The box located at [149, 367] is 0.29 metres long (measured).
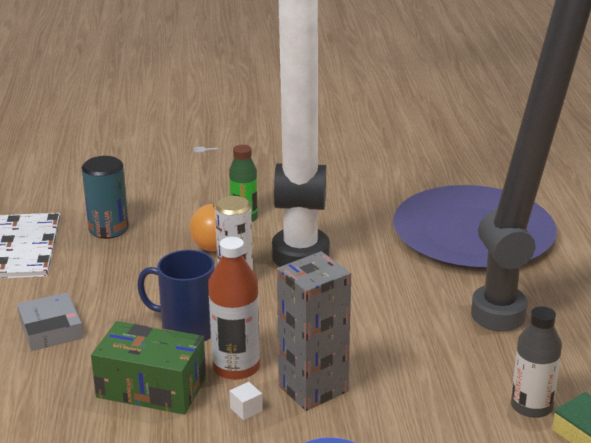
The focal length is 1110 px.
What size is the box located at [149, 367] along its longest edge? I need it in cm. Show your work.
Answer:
Physical size = 29.0 cm (your figure)
There's nothing to calculate: the length is 29.0 cm.
